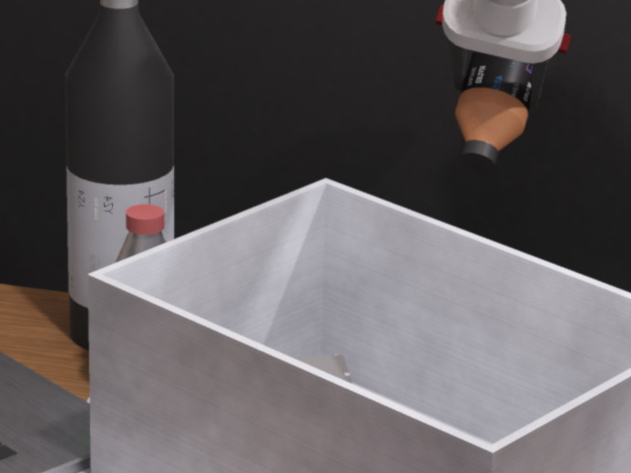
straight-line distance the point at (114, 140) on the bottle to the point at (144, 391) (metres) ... 0.26
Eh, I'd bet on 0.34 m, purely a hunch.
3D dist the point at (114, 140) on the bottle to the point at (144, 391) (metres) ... 0.26
